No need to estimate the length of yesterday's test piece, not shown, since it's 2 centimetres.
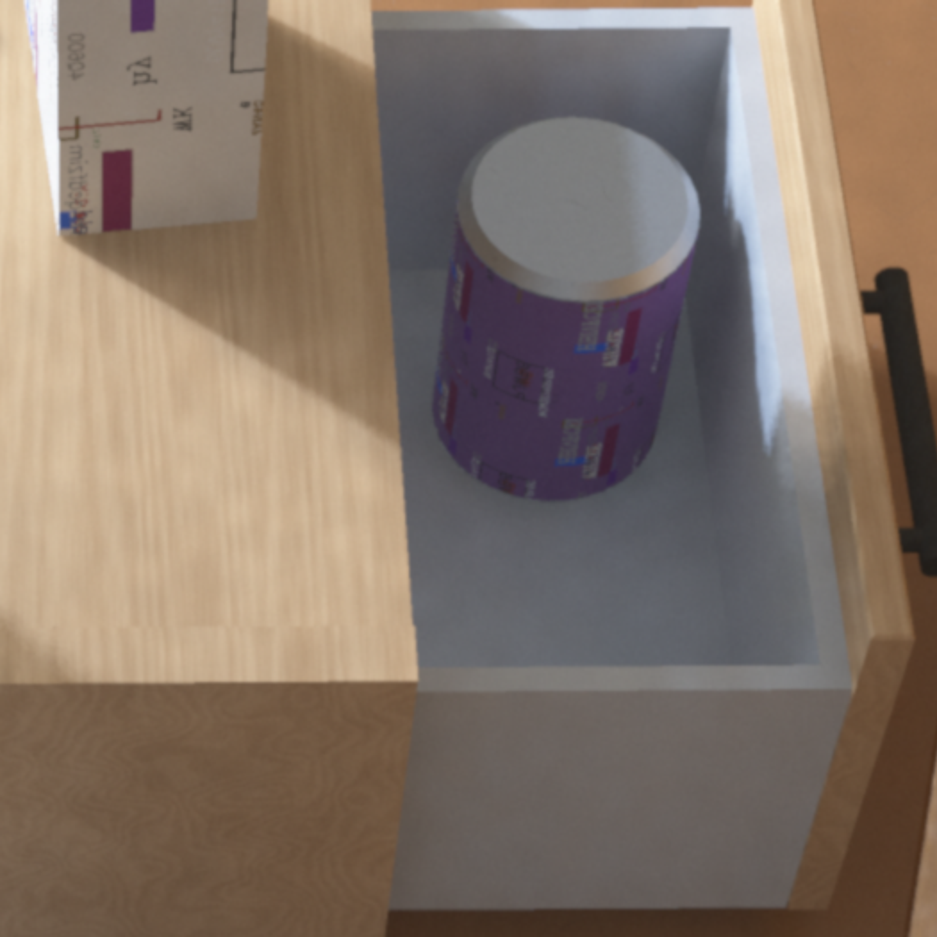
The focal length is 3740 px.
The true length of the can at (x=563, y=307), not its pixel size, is 12.5 centimetres.
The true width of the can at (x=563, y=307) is 7.2 centimetres.
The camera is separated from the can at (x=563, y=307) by 113 centimetres.
